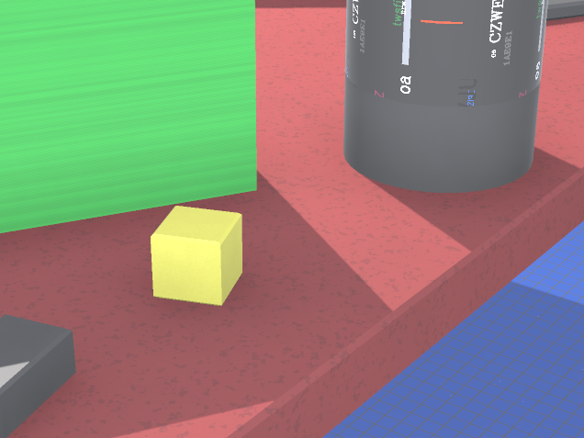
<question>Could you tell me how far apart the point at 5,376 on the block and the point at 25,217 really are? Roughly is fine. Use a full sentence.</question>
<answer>The vector from the point at 5,376 on the block to the point at 25,217 has a length of 14 cm.</answer>
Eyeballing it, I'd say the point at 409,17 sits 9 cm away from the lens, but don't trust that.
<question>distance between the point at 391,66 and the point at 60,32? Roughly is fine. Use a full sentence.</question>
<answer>The segment joining the point at 391,66 and the point at 60,32 has a length of 14 cm.</answer>
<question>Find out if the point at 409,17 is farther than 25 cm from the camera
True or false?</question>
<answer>True.</answer>
